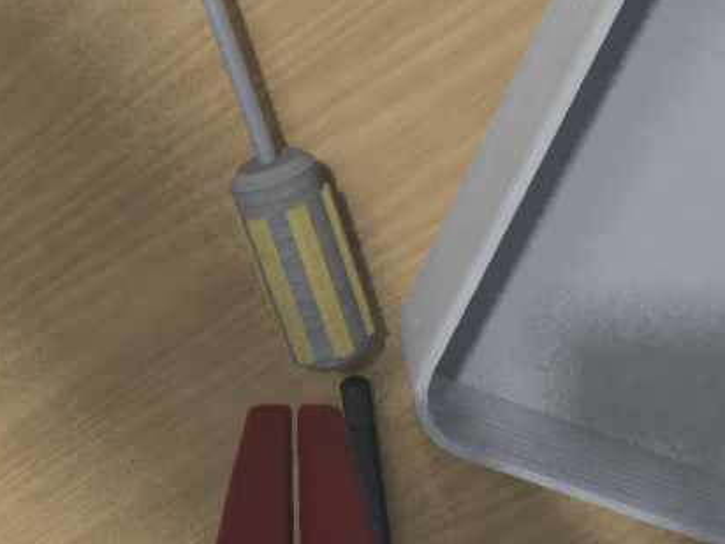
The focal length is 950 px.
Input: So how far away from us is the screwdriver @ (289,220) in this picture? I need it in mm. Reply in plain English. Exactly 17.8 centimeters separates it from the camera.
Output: It's 178 millimeters, as stated.
